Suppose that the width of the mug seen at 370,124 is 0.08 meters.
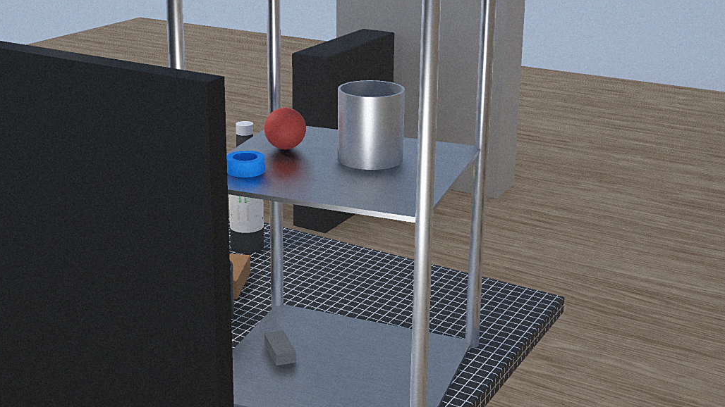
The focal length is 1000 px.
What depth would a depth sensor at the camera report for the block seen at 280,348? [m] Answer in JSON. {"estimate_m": 1.34}
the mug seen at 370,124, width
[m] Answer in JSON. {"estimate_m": 0.08}
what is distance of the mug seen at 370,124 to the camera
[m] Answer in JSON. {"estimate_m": 1.2}
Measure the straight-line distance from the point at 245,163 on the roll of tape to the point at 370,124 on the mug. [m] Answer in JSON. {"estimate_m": 0.16}
